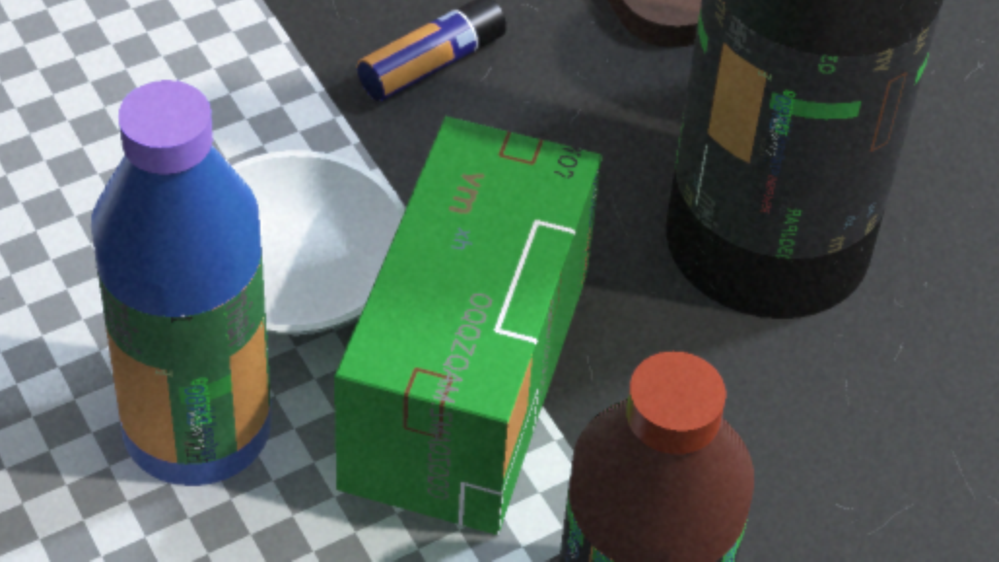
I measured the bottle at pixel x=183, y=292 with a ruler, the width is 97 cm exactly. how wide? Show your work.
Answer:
97 cm can't be right, so I'll go by the picture.
Distance from the camera ≈ 72.8 cm
Edges: (99, 288), (262, 277)
Size in the image = √((262 − 99)² + (288 − 277)²) = 163 px
Focal length ≈ 2090 px
Physical size = distance from the camera × size in the image / focal length = 72.8 × 163 / 2090 = 5.7 cm
